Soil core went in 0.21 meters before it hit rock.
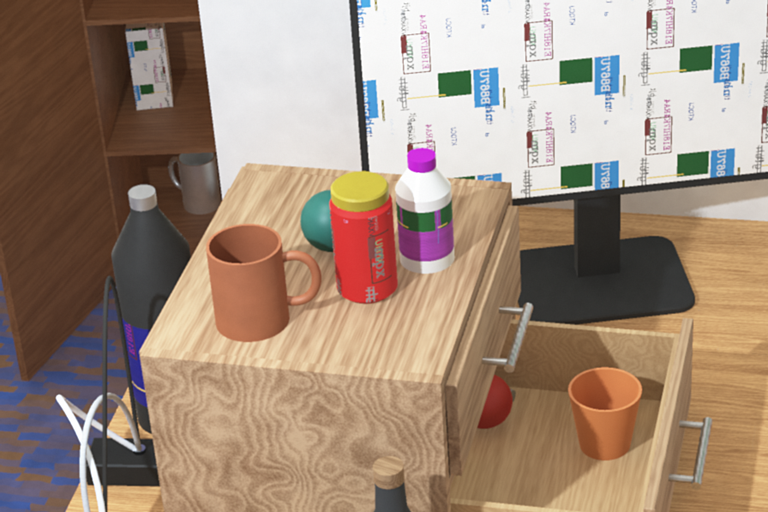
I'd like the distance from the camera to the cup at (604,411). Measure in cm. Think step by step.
Physical size ≈ 10.4 cm
Opposite edges: (605, 368), (605, 460)
Size in the image = 460 - 368 = 92 px
Focal length ≈ 2110 px
Distance = focal length × physical size / size in the image = 2110 × 10.4 / 92 = 238.5 cm
